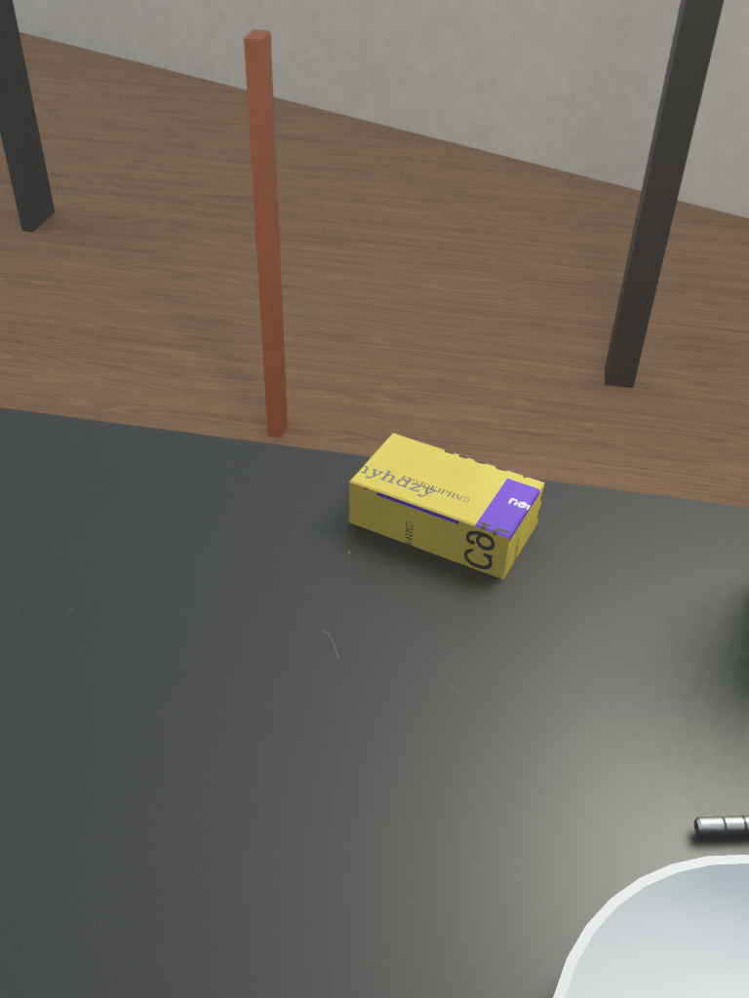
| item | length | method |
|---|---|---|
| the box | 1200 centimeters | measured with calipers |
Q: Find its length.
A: 1200 centimeters can't be right. It looks like about 8.8 centimeters.
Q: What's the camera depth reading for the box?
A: Roughly 44.4 centimeters from the viewpoint.
